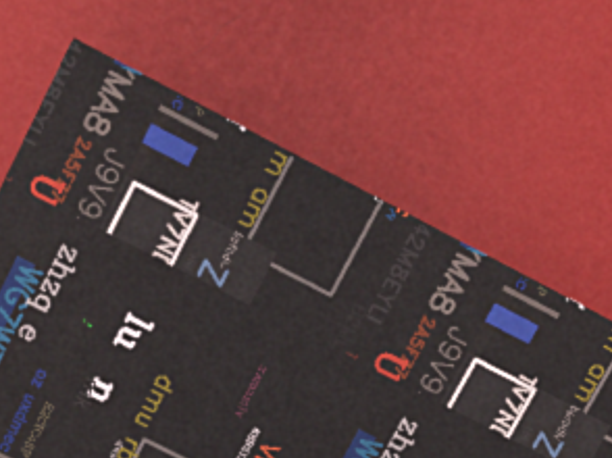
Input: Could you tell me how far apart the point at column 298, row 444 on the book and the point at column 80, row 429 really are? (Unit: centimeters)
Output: I get 5.8 cm.
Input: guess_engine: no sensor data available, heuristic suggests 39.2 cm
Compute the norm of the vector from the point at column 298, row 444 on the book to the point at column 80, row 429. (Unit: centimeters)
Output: They're about 5.8 cm apart.
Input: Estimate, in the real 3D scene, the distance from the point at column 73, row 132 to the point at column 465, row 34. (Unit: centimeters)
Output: Around 11.4 cm, point to point.
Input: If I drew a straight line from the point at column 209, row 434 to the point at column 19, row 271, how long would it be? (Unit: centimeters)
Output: About 6.5 cm.
